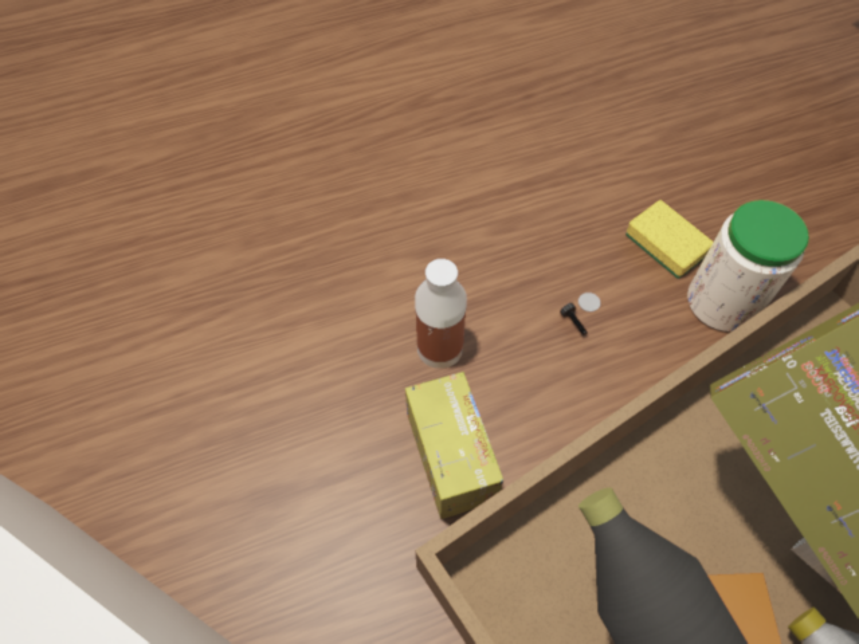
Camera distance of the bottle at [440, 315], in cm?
74 centimeters

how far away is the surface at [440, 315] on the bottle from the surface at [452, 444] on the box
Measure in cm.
13 centimeters

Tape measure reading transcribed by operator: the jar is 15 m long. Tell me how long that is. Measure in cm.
It looks closer to 15 centimeters, so I'd double-check that 15 m.

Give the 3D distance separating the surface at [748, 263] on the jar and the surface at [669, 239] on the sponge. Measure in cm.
15 centimeters

